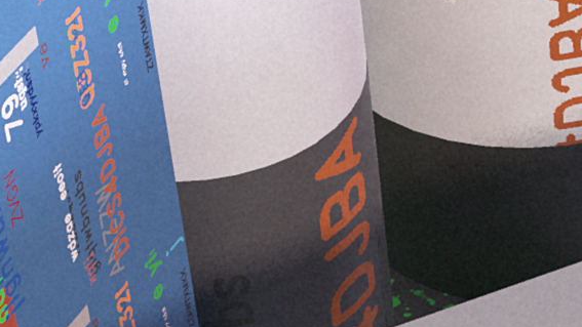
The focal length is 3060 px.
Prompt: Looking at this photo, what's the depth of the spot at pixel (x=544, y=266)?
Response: 23.8 inches

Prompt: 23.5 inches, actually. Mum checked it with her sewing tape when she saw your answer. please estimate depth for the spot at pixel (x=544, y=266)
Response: 23.5 inches

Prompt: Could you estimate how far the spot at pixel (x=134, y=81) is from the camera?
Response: 17.5 inches

